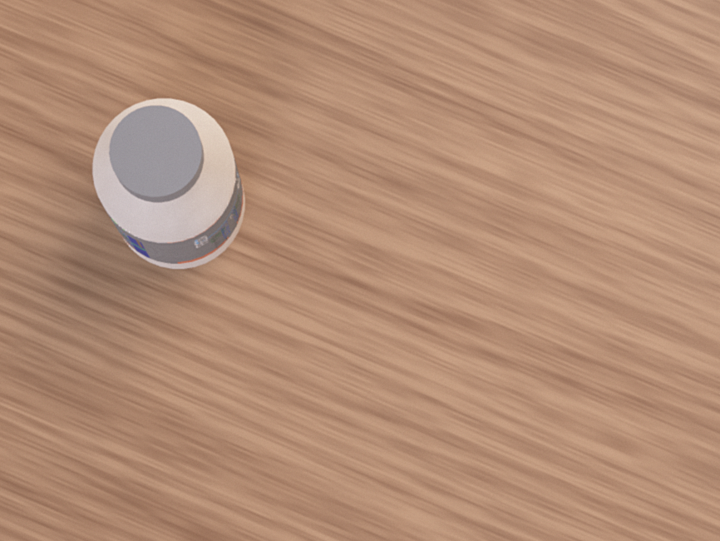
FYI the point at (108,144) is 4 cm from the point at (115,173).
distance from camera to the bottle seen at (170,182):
148 cm.
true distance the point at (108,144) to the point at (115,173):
4 cm.
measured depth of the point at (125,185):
148 cm.
